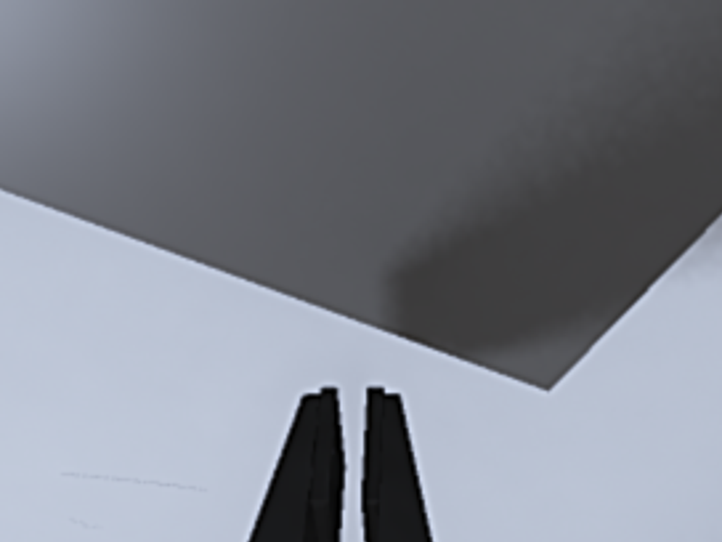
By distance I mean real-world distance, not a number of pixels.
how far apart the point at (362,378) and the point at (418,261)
approx. 3 cm
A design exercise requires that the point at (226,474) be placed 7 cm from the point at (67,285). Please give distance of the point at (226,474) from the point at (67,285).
approx. 5 cm
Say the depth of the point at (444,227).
approx. 12 cm
